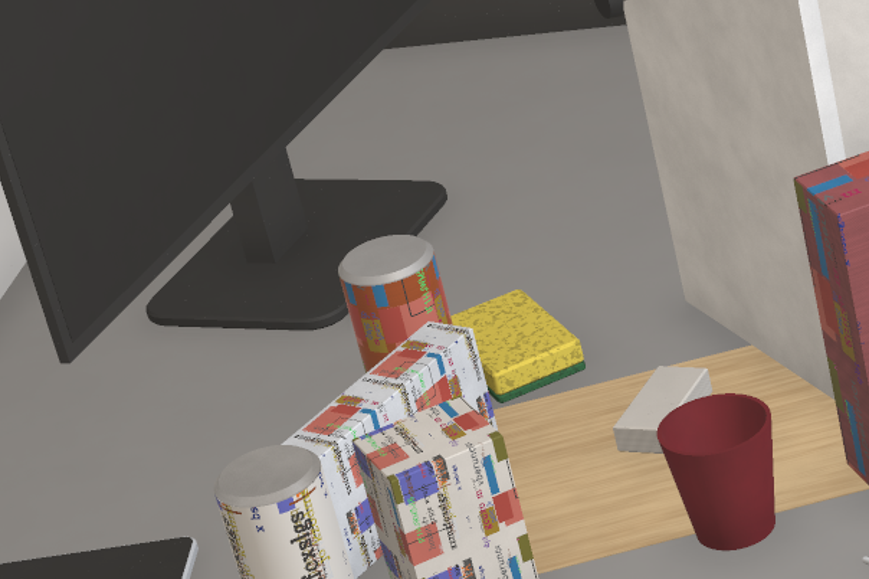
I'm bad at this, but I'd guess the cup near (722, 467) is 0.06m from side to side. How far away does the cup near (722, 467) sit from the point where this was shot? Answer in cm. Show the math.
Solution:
Real span ≈ 6.2 cm
Opposite edges: (672, 473), (773, 470)
Apparent span = √((773 − 672)² + (473 − 470)²) = 101 px
Focal length ≈ 3150 px
Distance from the camera = focal length × real span ÷ apparent span = 3150 × 6.2 ÷ 101 = 193.4 cm
